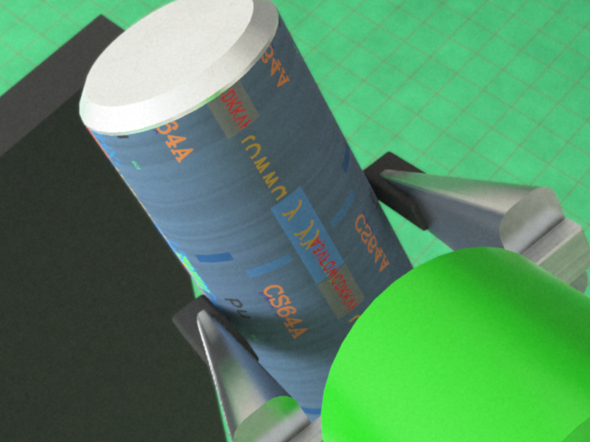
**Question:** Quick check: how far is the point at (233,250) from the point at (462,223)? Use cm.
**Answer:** about 5.5 cm

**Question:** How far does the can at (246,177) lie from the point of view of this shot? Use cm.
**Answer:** about 24.8 cm

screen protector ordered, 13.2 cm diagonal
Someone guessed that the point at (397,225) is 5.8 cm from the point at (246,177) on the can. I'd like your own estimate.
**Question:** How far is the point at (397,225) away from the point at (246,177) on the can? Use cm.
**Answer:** about 114.3 cm

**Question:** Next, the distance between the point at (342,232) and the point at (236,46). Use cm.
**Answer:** about 5.6 cm

